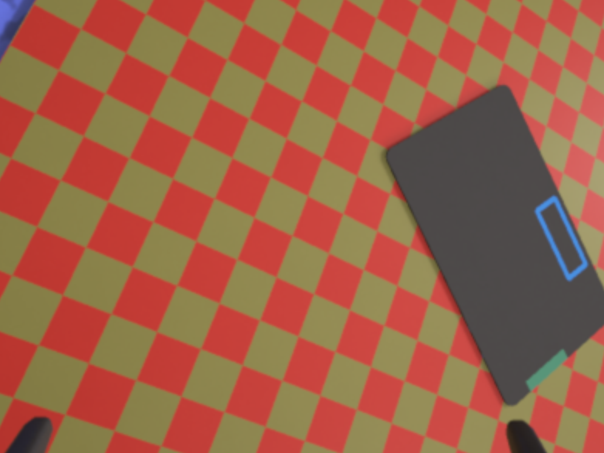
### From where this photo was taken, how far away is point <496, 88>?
It's roughly 0.21 m from the lens.

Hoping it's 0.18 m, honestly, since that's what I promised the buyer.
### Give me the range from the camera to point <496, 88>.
Close to 0.21 m.

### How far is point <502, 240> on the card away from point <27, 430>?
0.15 m or so.

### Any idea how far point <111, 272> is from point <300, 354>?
Straight line: 0.05 m.

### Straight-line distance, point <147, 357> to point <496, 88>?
Straight line: 0.13 m.

